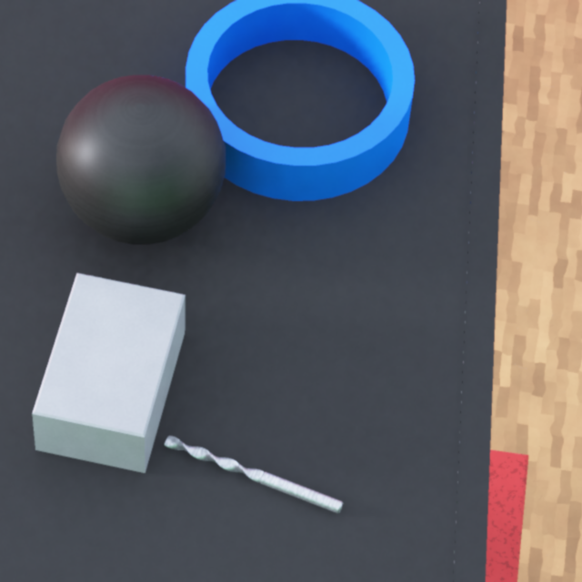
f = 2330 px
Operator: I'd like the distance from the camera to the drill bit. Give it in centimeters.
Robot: 87.3 centimeters
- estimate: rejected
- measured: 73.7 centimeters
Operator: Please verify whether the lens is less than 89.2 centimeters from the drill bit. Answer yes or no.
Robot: yes
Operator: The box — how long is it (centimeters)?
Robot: 5.9 centimeters
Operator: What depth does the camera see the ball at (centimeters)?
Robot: 74.5 centimeters
